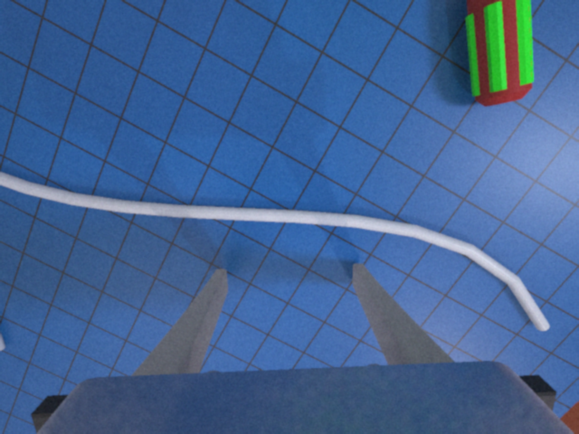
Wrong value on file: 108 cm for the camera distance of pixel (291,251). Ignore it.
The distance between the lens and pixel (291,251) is 15 cm.
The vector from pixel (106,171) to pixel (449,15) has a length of 16 cm.
